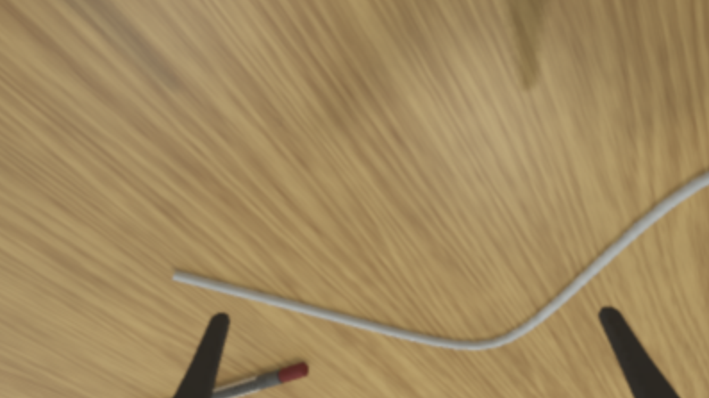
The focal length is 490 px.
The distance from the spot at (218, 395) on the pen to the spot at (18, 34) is 7.6 inches.
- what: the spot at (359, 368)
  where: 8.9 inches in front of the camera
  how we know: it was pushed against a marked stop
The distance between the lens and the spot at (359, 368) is 8.9 inches.
